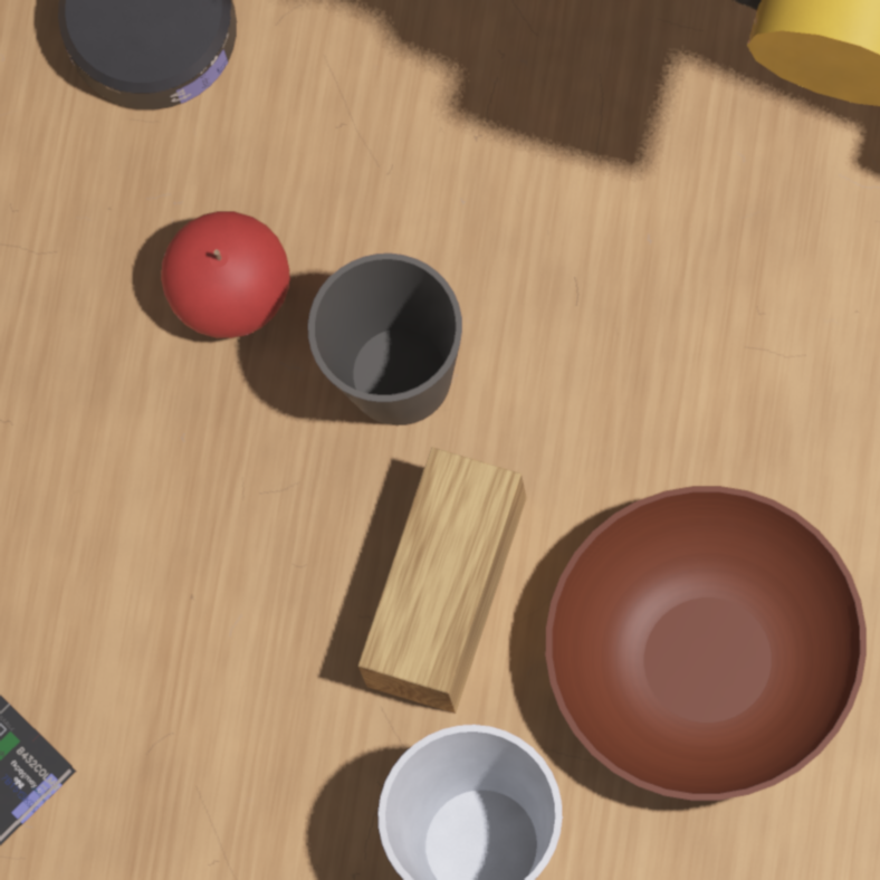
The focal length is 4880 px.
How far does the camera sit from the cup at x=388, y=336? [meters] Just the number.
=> 2.4
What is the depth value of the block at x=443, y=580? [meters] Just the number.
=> 2.3
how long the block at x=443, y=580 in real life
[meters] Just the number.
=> 0.1
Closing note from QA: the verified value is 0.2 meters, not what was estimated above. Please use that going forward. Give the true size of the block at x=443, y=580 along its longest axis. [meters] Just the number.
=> 0.2
